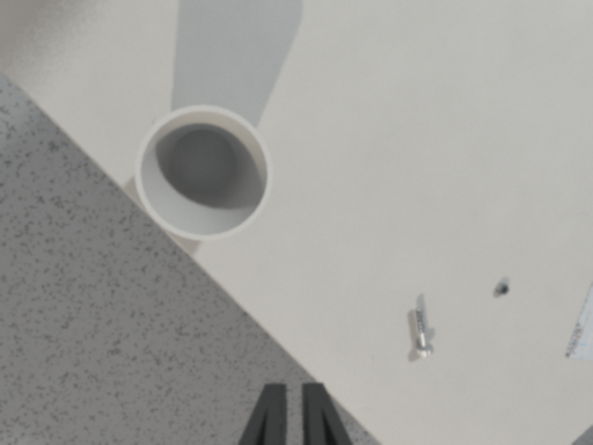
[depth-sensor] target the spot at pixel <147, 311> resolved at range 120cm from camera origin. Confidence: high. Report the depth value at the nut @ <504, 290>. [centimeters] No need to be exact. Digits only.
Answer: 41
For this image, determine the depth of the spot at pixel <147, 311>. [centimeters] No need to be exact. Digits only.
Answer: 120
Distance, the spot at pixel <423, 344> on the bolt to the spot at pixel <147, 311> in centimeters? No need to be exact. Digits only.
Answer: 97
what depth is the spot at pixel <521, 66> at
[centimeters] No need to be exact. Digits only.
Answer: 37
